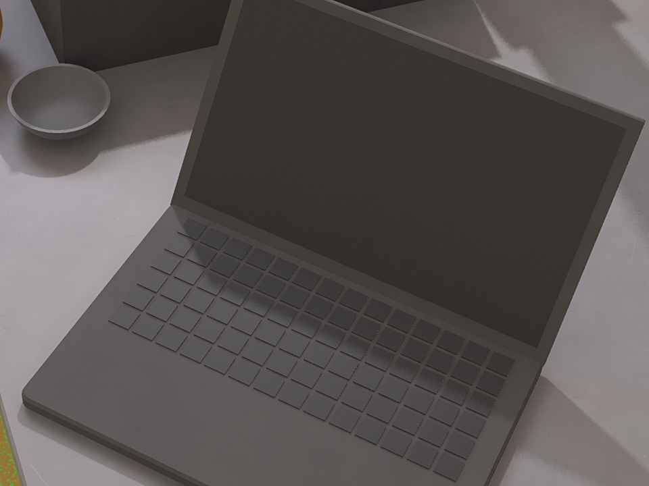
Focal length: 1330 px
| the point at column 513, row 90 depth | 897 mm |
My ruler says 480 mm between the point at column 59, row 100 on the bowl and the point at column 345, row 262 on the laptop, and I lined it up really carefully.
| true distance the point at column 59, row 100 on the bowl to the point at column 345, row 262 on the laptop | 480 mm |
